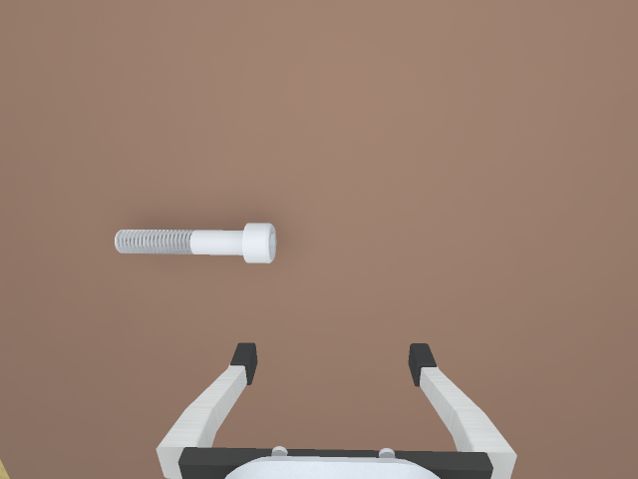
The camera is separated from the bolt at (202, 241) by 253 mm.
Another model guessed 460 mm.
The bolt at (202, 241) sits 253 mm from the camera.
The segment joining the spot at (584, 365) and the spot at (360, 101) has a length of 299 mm.
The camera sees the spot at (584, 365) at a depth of 294 mm.
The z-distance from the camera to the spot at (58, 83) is 242 mm.
